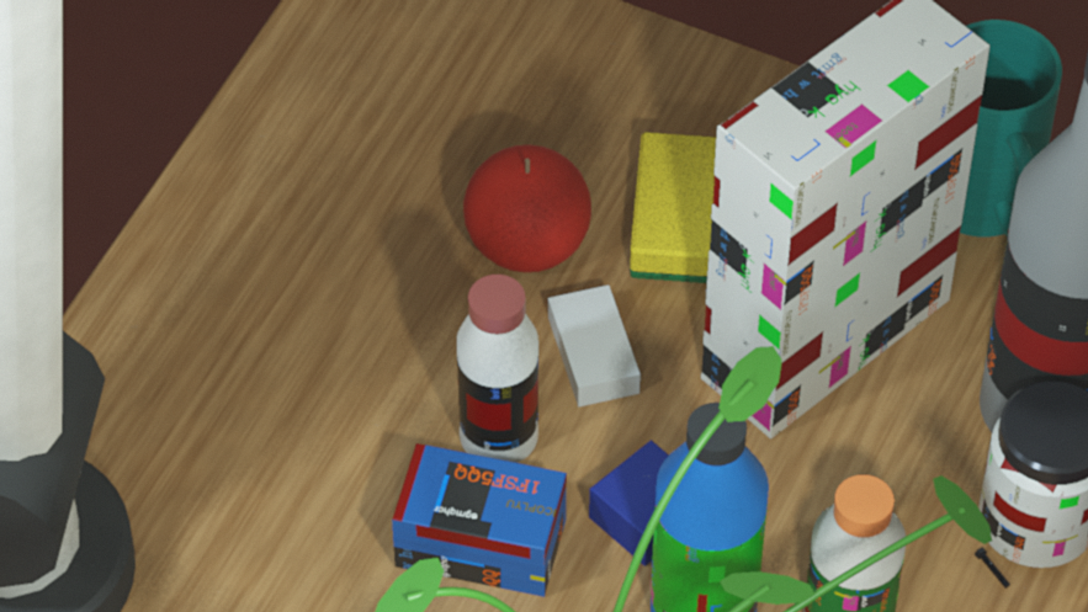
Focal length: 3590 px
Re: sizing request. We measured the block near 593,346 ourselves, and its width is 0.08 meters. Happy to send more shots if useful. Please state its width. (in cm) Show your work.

True span ~ 8.0 cm, as given
There's nothing to calculate: the width is 8.0 cm.
